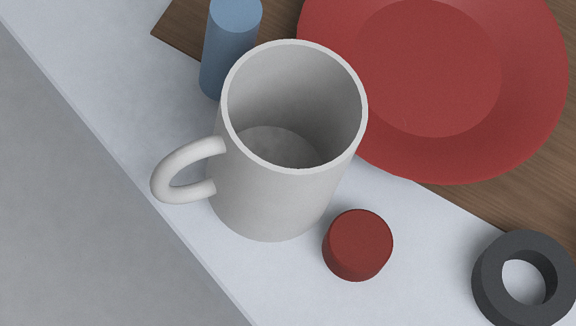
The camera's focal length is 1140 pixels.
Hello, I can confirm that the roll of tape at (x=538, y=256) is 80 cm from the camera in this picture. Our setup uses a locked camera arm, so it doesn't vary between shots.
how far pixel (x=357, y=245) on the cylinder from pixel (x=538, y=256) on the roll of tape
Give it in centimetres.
Straight line: 13 centimetres.
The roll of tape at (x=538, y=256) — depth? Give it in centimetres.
The stated value is 80 centimetres.
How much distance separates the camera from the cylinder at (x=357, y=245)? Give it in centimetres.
That's 77.9 centimetres.
